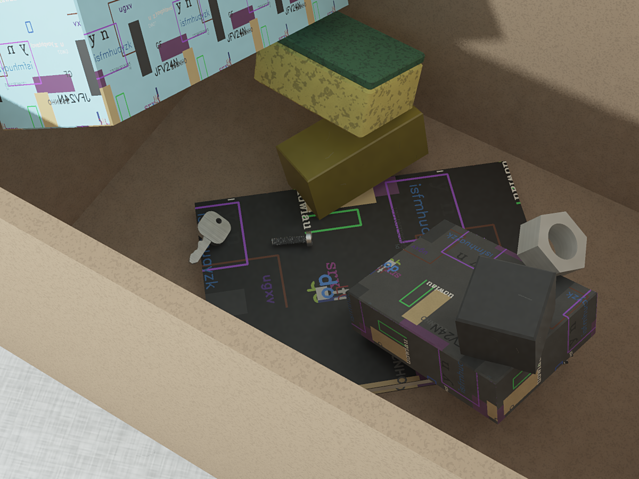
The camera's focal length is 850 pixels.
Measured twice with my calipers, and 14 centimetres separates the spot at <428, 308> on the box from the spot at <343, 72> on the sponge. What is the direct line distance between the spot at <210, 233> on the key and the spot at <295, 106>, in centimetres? approx. 12.8 centimeters
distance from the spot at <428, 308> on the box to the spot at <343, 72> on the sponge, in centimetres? 14 centimeters
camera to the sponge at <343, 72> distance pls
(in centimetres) approx. 47.5 centimeters
